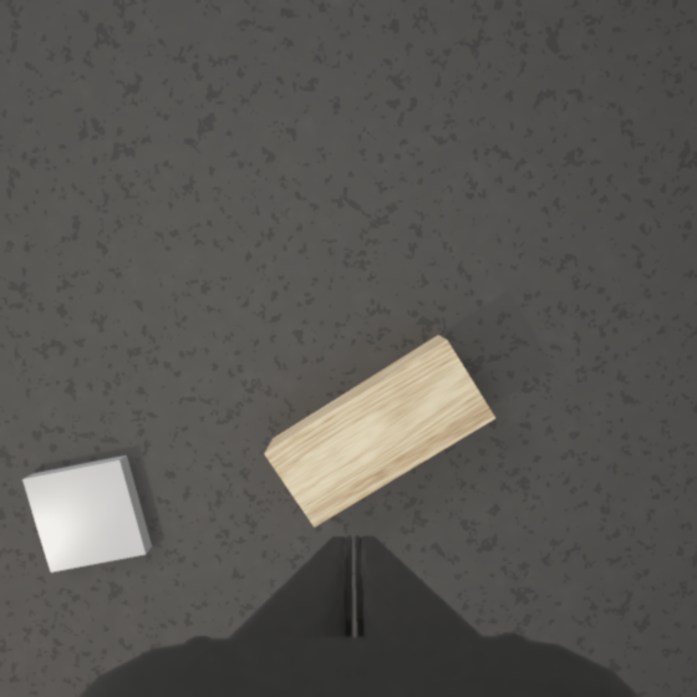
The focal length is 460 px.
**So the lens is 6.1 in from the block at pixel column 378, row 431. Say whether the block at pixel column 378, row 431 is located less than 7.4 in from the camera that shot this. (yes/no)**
Yes

